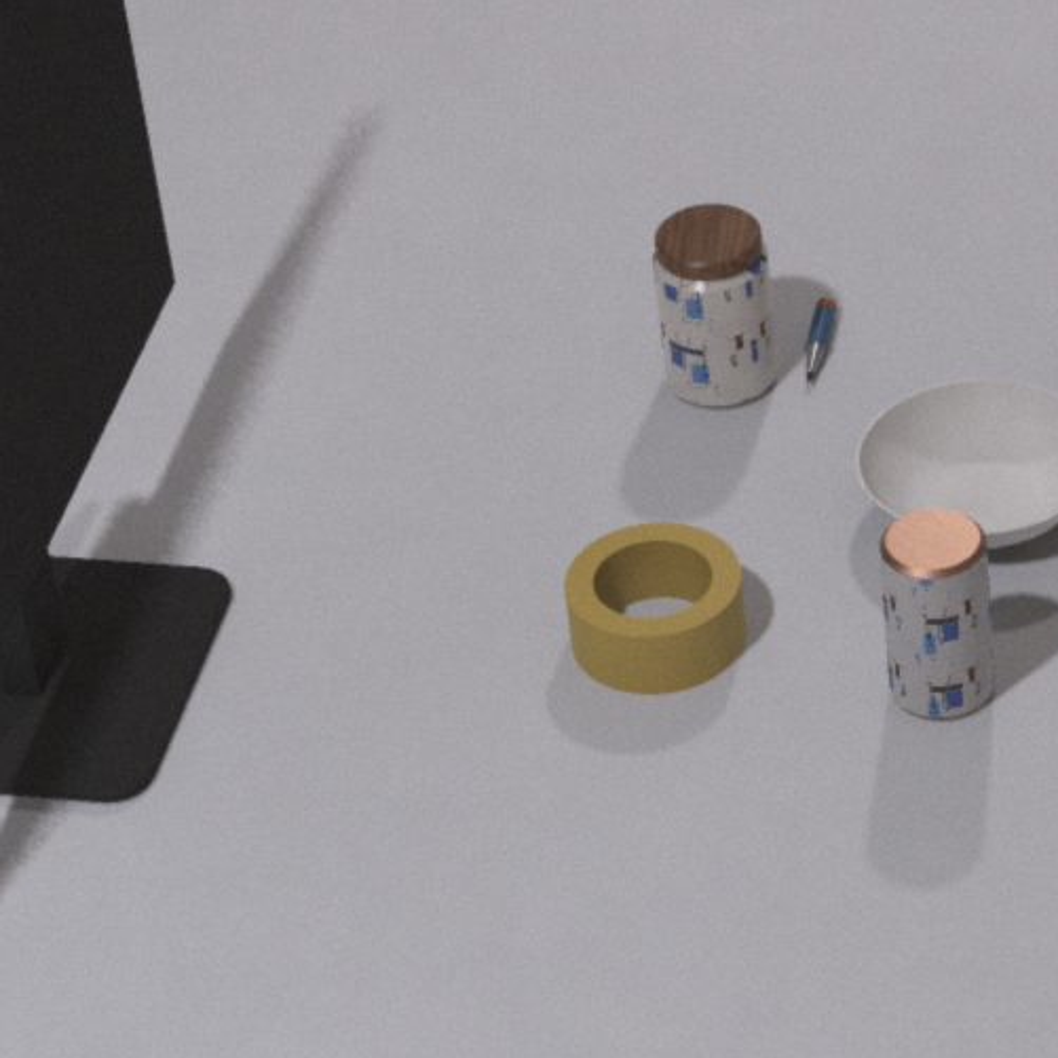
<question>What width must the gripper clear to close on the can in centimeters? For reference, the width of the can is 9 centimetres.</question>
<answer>9 centimetres</answer>
